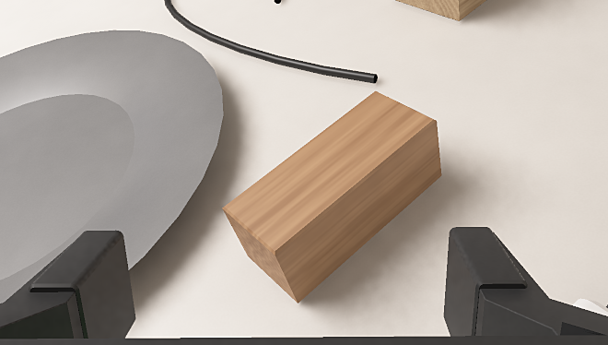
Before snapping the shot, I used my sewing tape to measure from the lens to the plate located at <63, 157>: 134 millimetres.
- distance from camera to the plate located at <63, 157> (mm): 134
